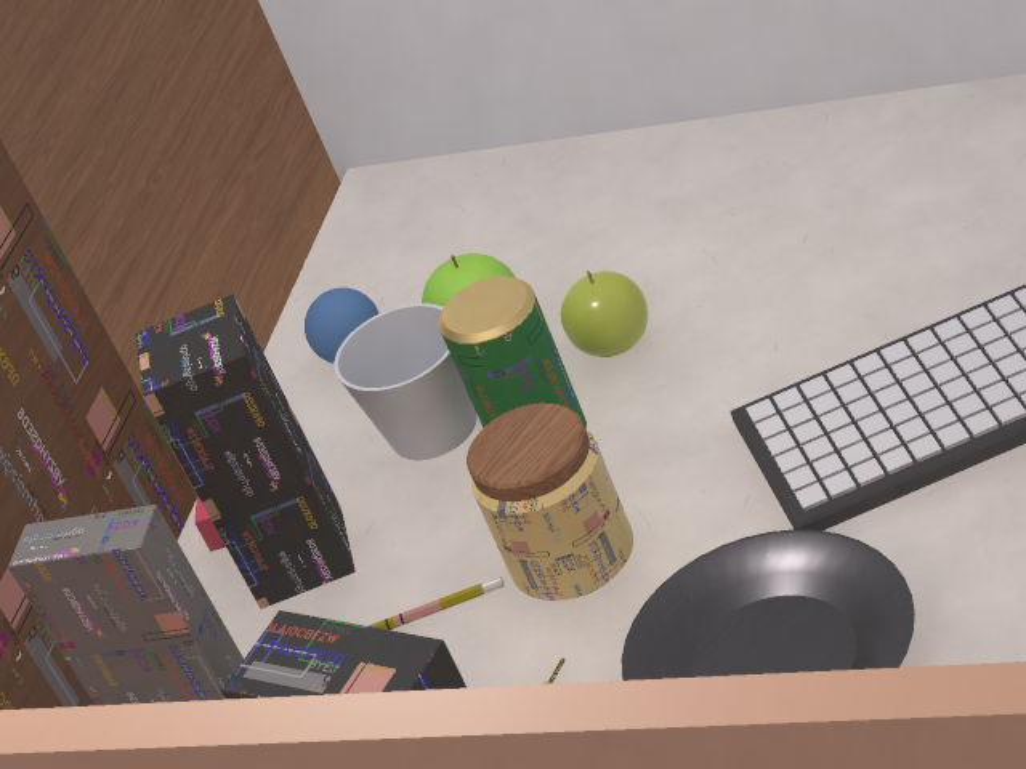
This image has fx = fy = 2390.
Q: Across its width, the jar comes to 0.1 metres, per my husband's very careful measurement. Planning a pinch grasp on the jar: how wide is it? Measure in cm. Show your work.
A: True size ≈ 10.0 cm (given)
No estimate is needed, so the answer is 10.0 cm.
